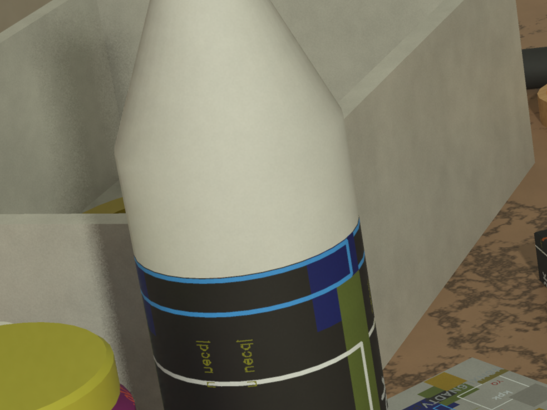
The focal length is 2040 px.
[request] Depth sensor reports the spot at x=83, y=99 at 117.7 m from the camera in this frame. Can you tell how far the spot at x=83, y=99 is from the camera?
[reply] I think there's been a mix-up: it looks like 117.7 centimetres, not 117.7 m.
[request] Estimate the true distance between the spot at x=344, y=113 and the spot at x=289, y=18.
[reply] 27.7 centimetres
